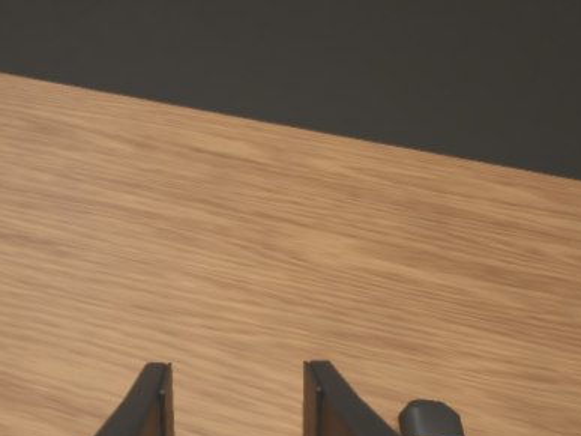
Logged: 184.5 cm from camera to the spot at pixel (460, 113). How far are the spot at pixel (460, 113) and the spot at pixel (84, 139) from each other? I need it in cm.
Approx. 170.4 cm.

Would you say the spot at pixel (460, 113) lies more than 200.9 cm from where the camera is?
Nope.

